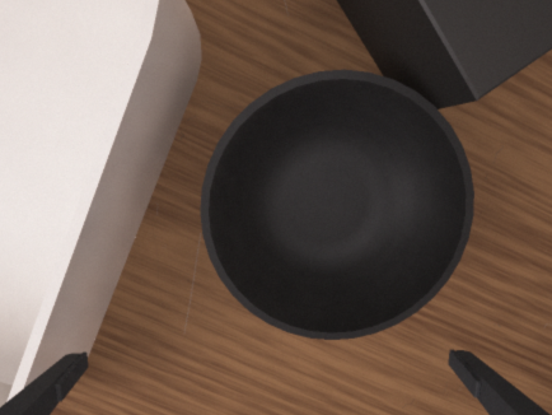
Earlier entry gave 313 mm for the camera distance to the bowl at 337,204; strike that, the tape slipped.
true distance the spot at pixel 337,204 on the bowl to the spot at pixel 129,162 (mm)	88
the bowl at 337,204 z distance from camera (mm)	157
